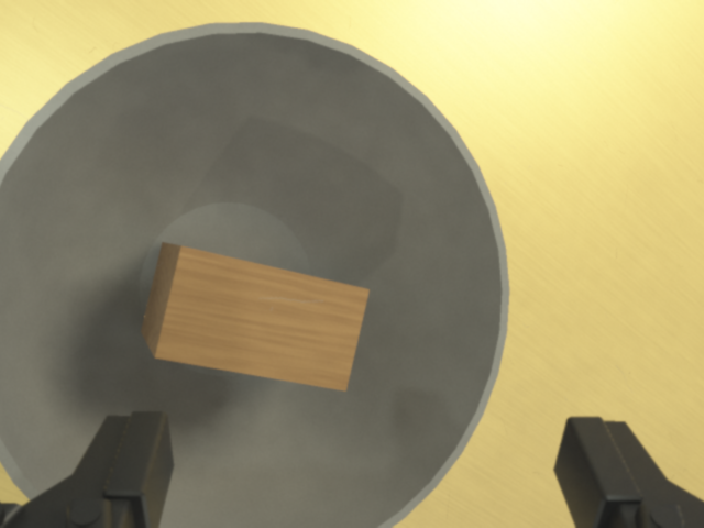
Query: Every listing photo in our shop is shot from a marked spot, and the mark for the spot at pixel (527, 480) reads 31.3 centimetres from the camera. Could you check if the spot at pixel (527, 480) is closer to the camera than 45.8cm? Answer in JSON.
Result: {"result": true}
